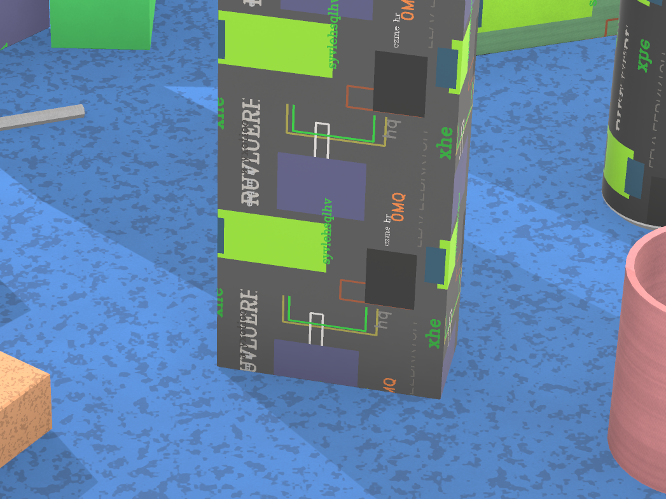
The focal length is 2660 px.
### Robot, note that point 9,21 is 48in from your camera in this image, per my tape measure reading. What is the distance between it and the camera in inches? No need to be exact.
48

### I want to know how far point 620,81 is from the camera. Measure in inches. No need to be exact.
43

